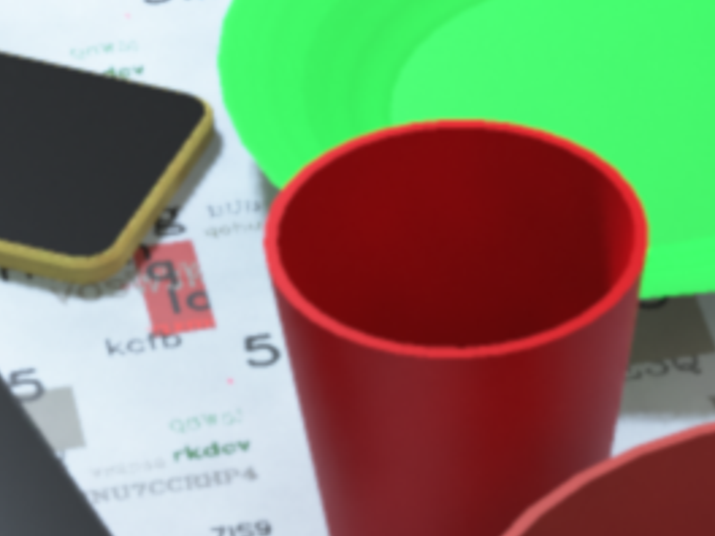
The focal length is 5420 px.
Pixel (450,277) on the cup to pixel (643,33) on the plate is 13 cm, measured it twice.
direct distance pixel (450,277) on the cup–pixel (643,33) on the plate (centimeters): 13
